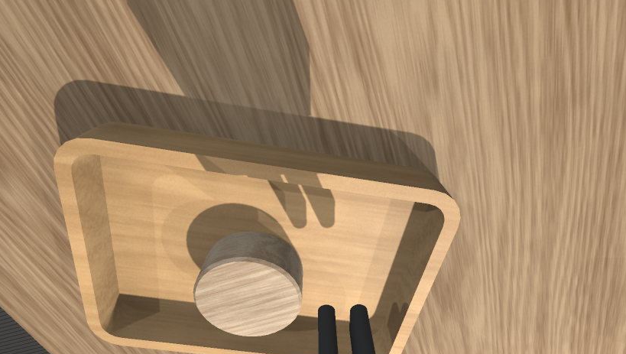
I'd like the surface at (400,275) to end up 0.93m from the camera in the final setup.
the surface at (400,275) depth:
0.171m
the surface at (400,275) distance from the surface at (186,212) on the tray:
0.117m
